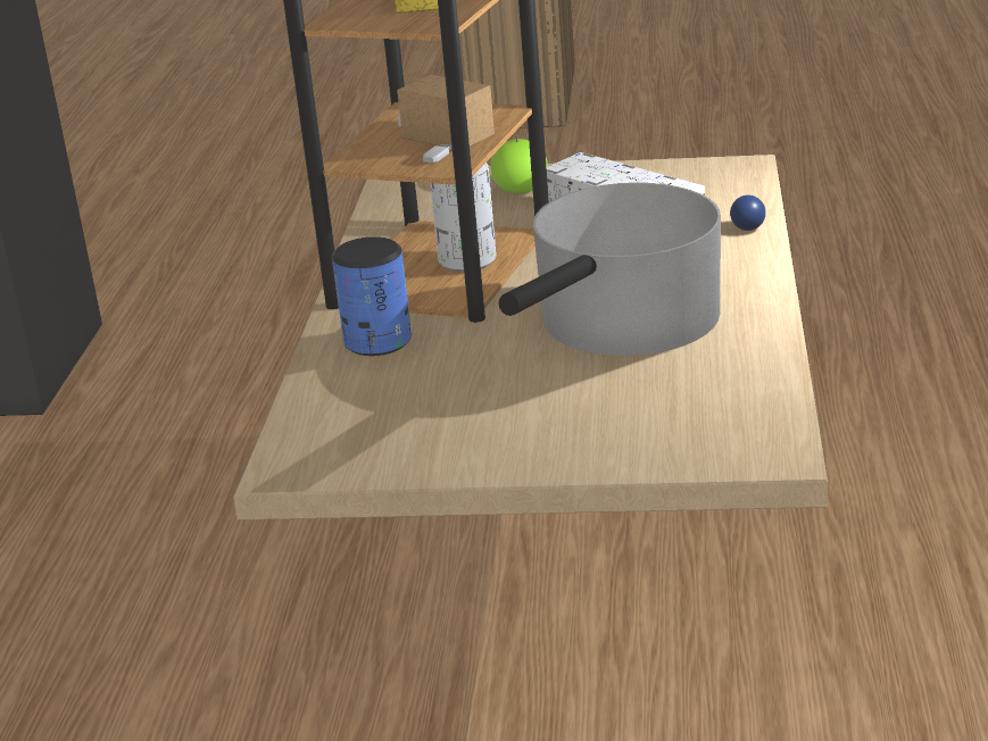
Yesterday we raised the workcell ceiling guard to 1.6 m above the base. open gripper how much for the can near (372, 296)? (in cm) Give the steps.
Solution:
Depth ≈ 178.0 cm
Edge pixels: (338, 300), (405, 292)
Size in pixels = sqrt((405 - 338)^2 + (300 - 292)^2) = 67 px
Focal length ≈ 1690 px
True size = depth * size in pixels / focal length = 178.0 * 67 / 1690 = 7.1 cm
